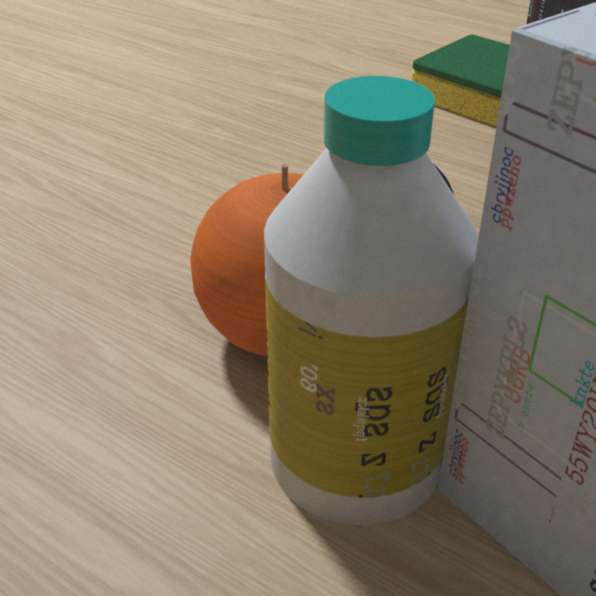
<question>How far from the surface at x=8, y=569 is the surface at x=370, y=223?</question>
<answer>~16.6 cm</answer>
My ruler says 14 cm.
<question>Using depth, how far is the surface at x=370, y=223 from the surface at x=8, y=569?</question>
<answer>That's given as 14 cm.</answer>
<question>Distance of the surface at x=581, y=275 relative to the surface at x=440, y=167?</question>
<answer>I get 24.8 cm.</answer>
